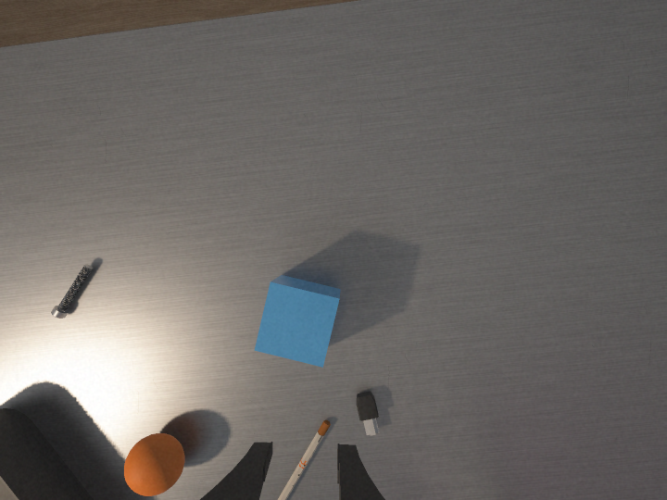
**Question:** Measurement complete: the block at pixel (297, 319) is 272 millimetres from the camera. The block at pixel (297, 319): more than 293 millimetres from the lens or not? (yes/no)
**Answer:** No

